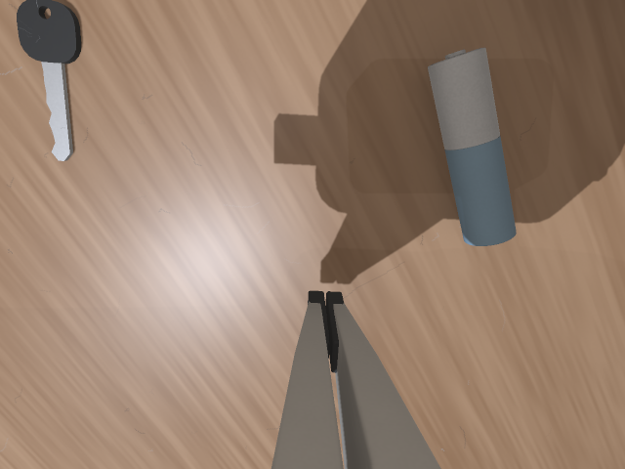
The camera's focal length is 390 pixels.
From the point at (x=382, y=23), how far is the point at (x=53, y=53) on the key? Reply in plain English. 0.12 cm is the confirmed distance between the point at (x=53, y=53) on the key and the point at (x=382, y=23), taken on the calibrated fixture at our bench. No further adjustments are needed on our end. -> About 11.2 cm, going by the photo. Is 0.12 cm a typo?
